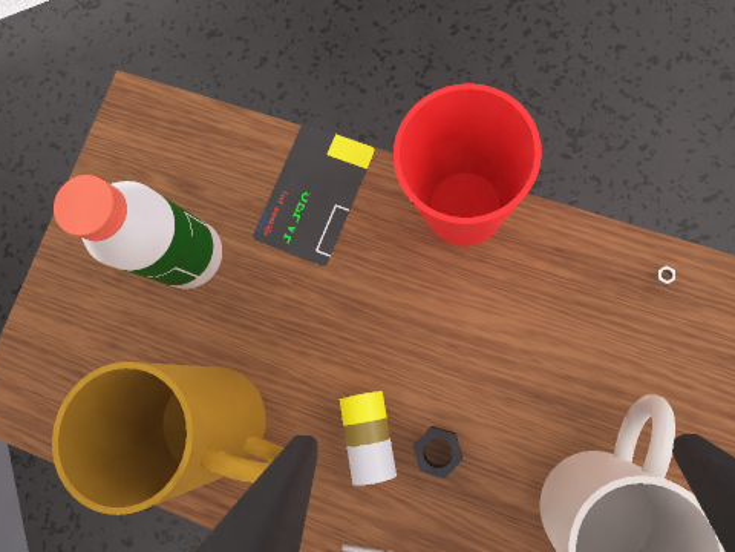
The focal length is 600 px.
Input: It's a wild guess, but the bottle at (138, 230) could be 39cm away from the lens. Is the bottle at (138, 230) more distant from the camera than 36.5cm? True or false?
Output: false
